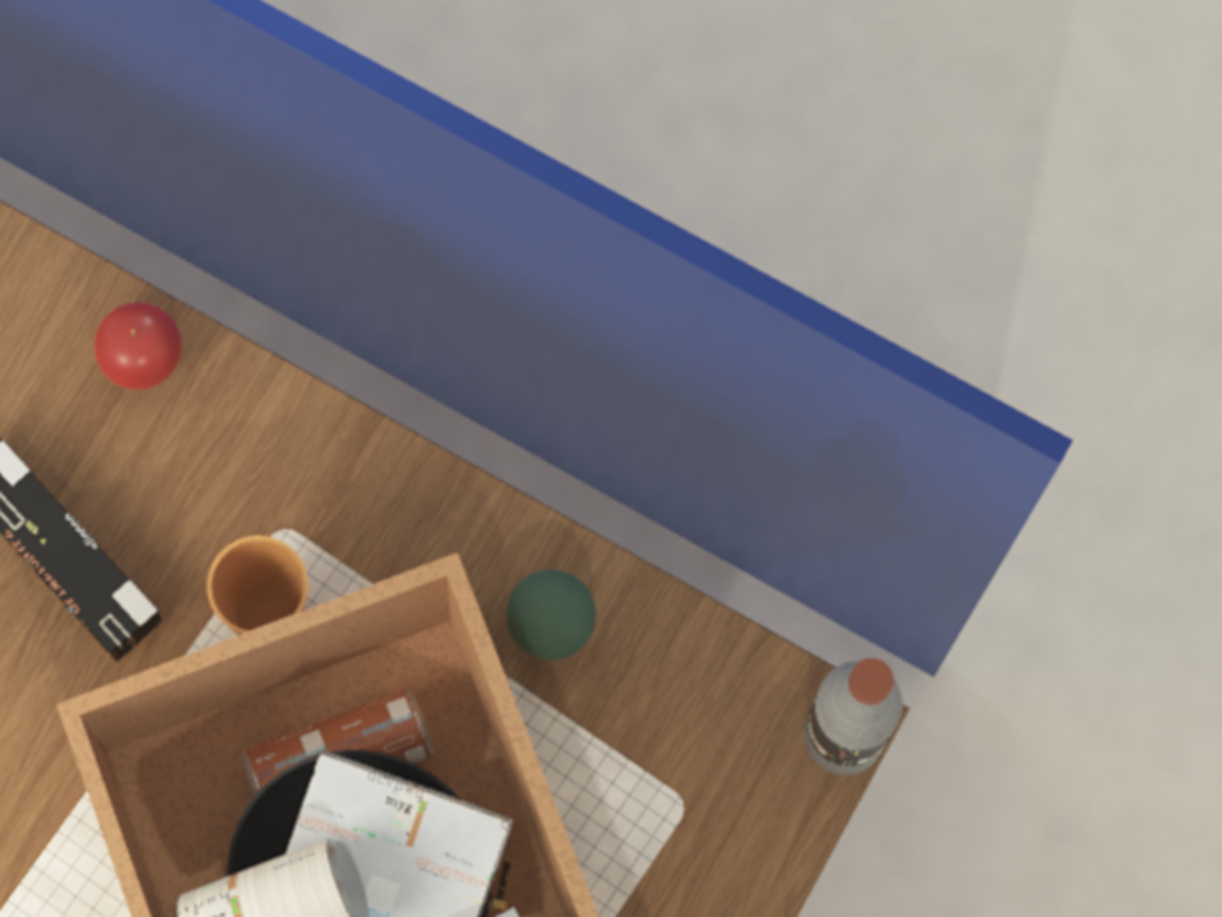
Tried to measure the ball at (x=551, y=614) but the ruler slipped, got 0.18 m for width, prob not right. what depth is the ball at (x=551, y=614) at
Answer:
2.79 m
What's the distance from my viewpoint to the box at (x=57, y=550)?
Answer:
2.83 m
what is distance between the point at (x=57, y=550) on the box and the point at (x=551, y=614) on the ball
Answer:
0.37 m
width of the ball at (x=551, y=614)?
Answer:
0.06 m
